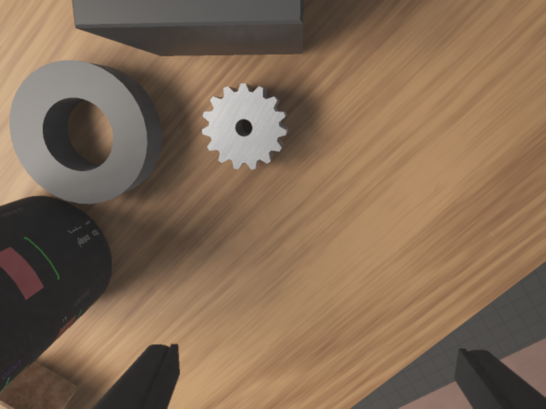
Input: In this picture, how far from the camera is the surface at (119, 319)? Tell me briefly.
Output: 8.5 inches or so.
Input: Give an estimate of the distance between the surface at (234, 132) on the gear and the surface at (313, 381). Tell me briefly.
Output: About 5.6 inches, straight-line.
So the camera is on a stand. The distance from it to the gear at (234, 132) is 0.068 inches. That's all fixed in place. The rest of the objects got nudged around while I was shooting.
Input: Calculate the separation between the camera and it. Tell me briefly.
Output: That 0.068 inches doesn't fit this picture. I'd estimate 6.5 inches.
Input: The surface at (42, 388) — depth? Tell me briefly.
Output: 8.4 inches, roughly.
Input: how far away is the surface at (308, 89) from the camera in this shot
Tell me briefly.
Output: It's about 7 inches away.
